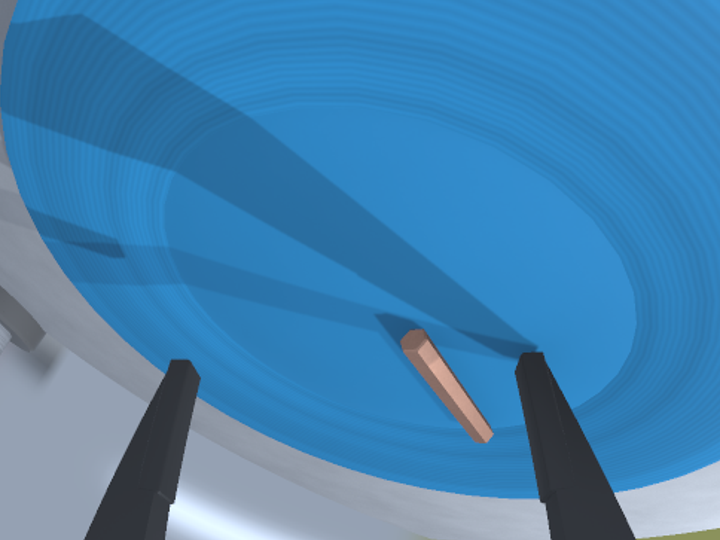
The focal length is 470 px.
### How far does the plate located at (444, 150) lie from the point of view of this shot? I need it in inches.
~3.2 inches

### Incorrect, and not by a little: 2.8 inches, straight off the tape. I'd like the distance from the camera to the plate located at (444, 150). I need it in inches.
2.8 inches

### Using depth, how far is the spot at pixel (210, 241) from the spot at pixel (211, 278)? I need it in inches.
~0.7 inches

